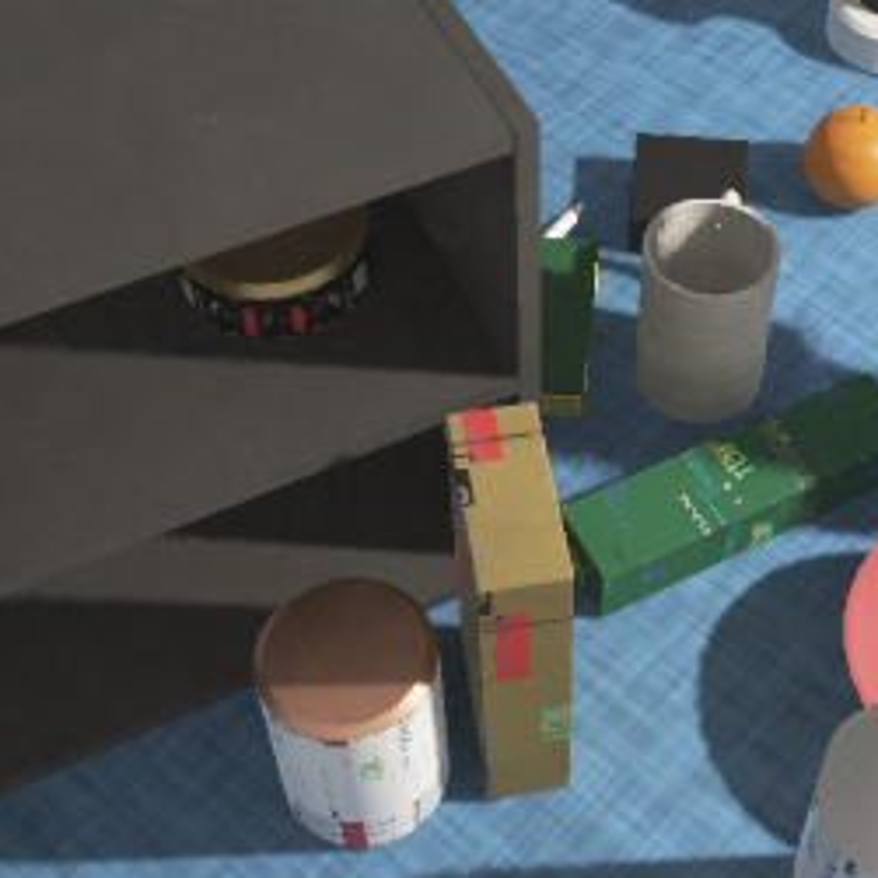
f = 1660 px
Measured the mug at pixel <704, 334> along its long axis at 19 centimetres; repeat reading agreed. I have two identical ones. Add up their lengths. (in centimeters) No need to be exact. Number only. 38
